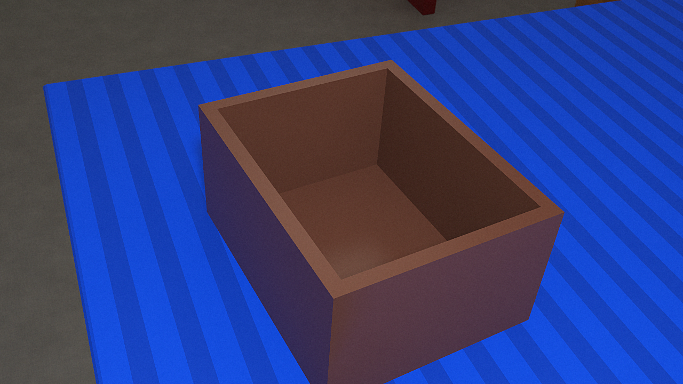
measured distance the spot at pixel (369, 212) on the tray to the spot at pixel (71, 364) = 1059 mm
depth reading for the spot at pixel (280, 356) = 234 mm
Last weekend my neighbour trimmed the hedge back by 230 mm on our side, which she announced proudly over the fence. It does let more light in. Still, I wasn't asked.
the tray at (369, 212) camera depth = 286 mm
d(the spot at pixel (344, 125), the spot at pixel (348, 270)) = 60 mm
